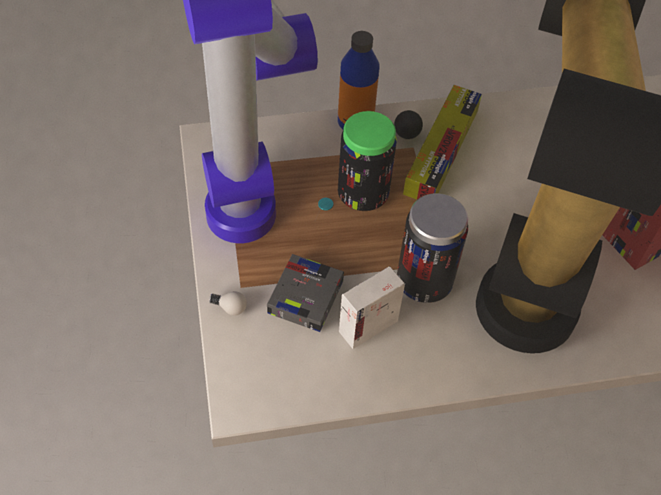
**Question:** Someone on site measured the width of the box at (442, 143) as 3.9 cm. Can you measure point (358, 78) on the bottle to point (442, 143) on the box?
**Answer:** 12.1 cm.

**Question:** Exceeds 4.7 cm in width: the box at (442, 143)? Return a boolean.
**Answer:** False

